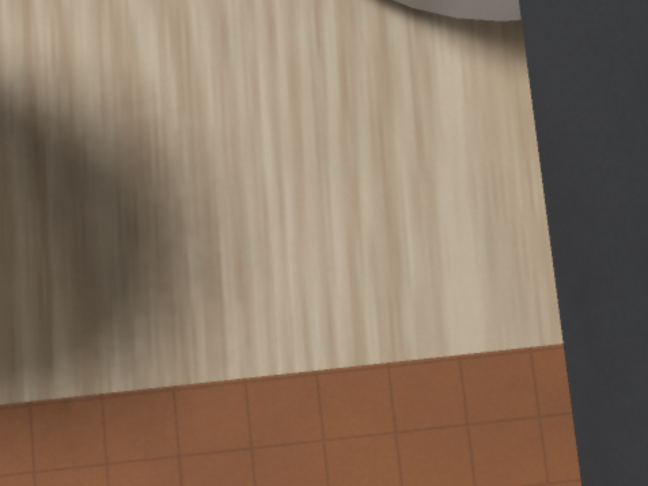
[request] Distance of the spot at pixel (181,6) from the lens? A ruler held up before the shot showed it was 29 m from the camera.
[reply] About 29 in, going by the photo. Is 29 m a typo?
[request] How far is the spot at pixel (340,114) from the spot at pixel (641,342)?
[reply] 9 in
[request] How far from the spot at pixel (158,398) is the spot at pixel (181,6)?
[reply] 3 in
